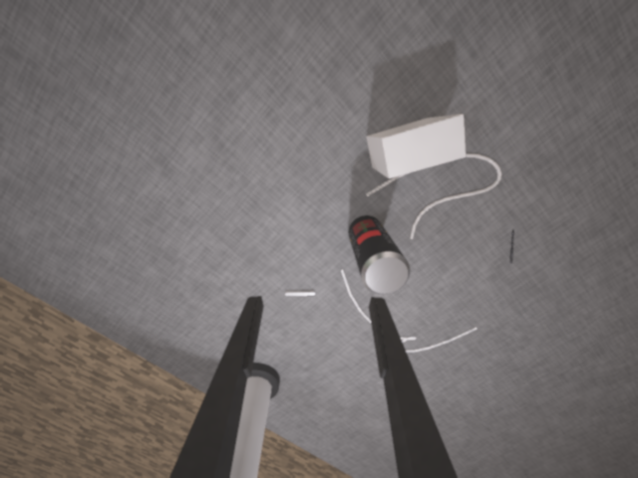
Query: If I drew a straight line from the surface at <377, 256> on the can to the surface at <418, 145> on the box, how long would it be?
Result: Roughly 0.121 metres
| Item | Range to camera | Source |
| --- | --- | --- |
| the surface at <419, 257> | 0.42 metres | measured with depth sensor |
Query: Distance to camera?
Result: 0.42 metres
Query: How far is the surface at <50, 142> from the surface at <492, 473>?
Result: Roughly 1.149 metres
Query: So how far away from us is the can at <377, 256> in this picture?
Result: Roughly 0.27 metres
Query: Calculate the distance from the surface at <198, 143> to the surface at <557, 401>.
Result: Roughly 0.866 metres
